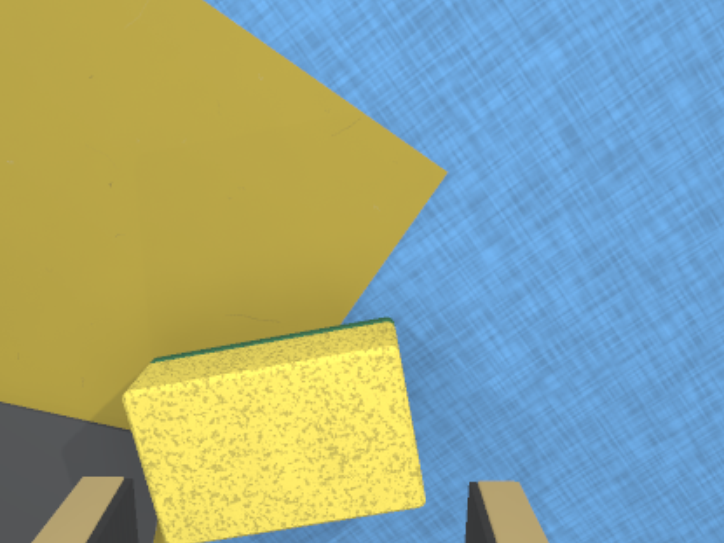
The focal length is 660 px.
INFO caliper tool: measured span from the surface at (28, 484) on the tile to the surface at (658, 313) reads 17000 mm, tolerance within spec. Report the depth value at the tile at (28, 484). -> 303 mm or so.
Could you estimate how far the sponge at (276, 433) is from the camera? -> It's about 256 mm away.
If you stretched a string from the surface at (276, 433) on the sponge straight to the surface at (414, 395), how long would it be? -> Around 70 mm.
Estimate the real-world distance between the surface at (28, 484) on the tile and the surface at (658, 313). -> 17000 mm can't be right. It looks like about 295 mm.
